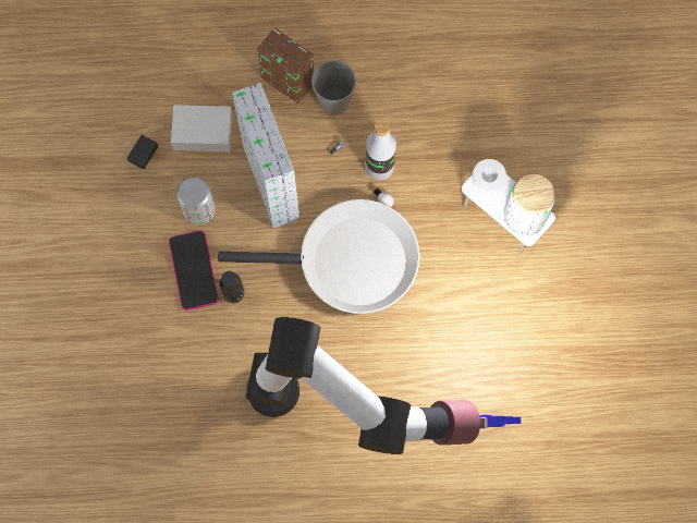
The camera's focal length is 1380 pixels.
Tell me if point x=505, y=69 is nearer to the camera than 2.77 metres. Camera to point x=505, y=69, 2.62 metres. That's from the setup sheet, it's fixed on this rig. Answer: Yes
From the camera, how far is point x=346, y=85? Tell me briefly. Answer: Depth: 2.58 metres.
